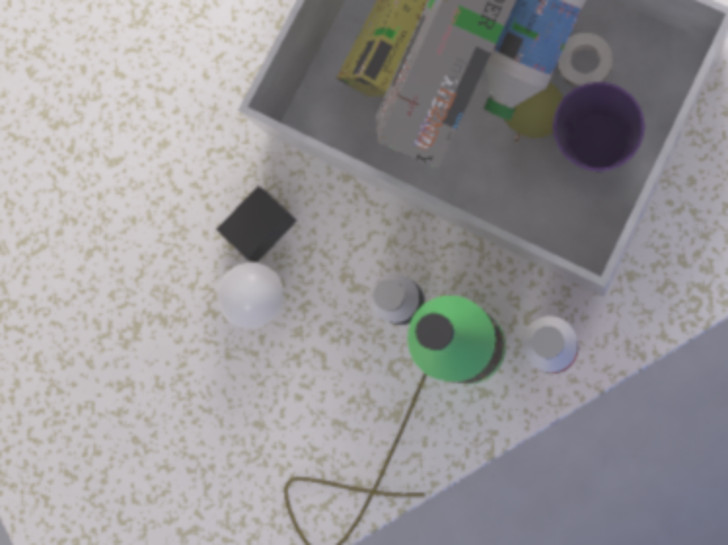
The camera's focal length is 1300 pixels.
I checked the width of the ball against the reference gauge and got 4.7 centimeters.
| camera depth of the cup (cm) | 101.6 |
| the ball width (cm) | 4.7 |
